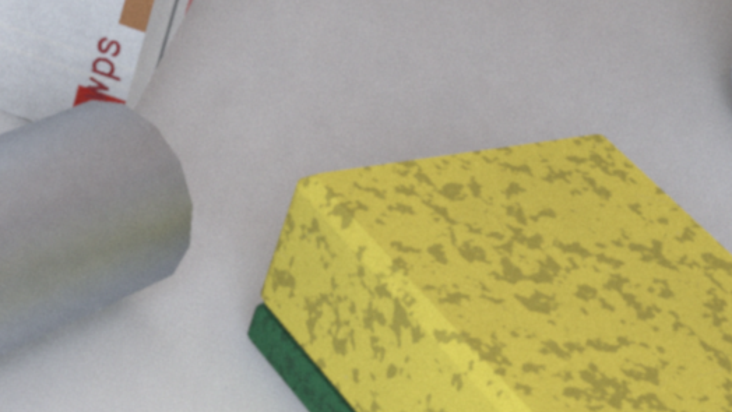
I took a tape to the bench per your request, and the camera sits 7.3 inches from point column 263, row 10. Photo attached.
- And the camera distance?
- 7.3 inches
